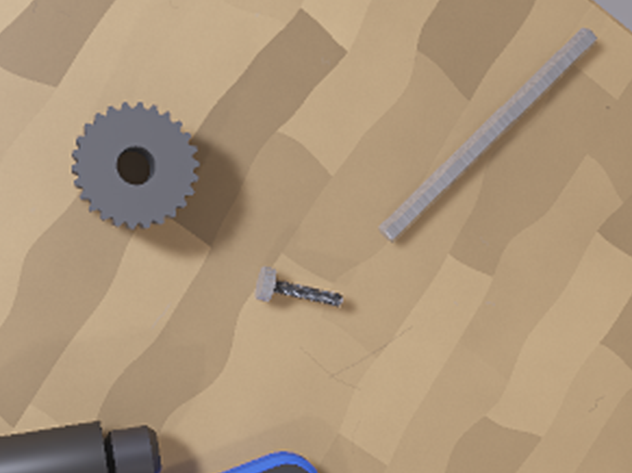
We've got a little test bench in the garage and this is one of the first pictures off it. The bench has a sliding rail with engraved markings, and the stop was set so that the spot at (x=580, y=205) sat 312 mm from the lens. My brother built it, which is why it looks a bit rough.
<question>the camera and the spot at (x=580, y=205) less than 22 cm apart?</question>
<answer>No</answer>
